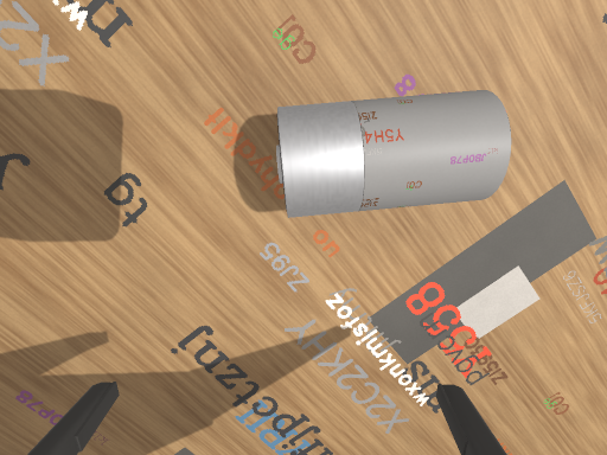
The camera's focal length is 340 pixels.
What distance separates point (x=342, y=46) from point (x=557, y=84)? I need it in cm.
approx. 7.6 centimeters
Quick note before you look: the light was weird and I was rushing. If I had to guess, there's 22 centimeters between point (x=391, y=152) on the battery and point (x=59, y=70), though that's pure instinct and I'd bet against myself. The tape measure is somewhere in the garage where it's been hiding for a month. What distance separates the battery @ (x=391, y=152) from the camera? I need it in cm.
approx. 8.9 centimeters
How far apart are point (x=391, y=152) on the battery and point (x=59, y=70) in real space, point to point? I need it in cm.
approx. 10.6 centimeters
